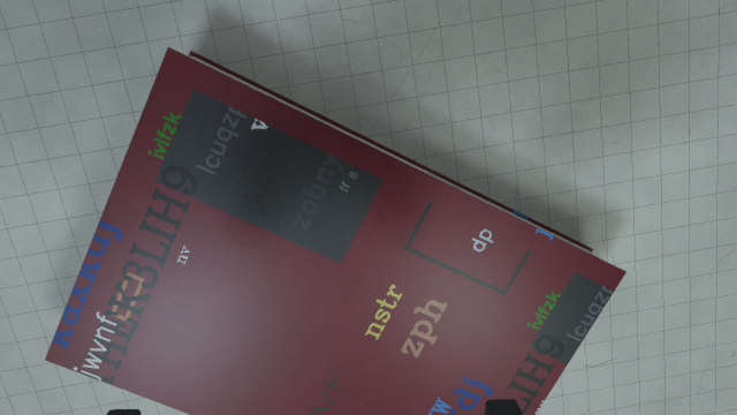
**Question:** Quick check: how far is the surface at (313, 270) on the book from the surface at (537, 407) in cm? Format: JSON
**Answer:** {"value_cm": 11}

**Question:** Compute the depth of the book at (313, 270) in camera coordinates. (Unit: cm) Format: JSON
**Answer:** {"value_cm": 19.6}

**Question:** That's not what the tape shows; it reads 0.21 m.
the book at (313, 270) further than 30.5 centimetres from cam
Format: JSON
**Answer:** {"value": false}

